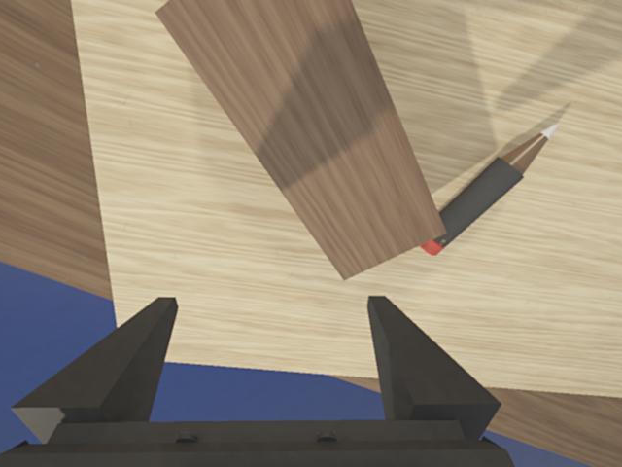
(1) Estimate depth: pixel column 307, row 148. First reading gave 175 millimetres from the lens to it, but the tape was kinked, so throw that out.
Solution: roughly 132 millimetres
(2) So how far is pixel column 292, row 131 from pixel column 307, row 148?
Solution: roughly 9 millimetres
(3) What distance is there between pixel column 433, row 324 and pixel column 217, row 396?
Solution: roughly 1834 millimetres
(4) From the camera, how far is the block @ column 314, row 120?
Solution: roughly 126 millimetres
